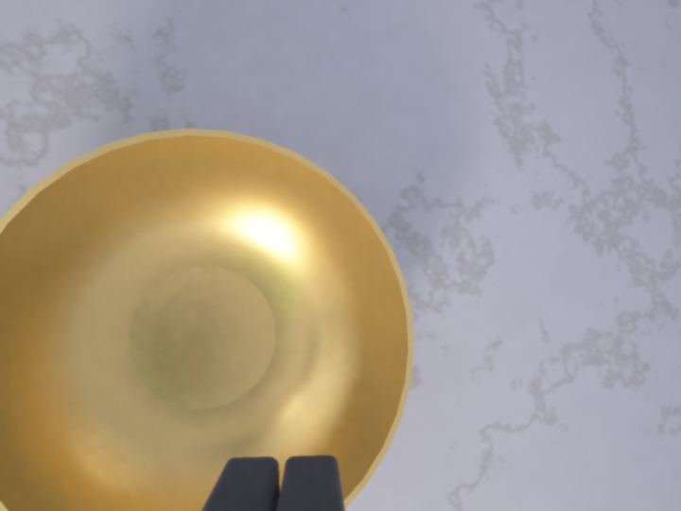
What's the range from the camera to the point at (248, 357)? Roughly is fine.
0.26 m
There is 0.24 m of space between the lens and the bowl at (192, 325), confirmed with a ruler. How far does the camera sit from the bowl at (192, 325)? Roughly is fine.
0.24 m
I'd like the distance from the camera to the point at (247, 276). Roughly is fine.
0.25 m
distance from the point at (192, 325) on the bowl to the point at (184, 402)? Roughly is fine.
0.04 m
